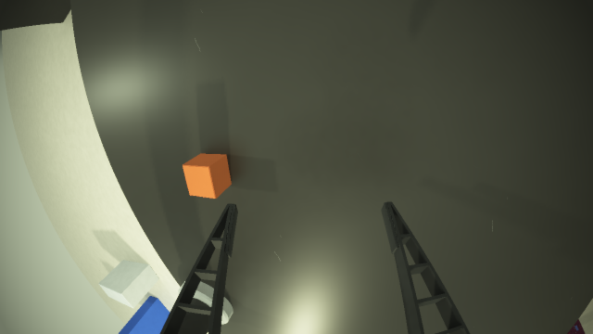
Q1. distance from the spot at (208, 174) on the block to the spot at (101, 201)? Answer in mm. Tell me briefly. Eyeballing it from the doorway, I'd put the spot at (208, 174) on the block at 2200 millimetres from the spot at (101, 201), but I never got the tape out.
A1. ~1908 millimetres

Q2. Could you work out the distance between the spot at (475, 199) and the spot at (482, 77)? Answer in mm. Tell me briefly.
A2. That's roughly 99 millimetres.

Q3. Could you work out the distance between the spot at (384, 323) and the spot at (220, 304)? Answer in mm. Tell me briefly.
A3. About 250 millimetres.

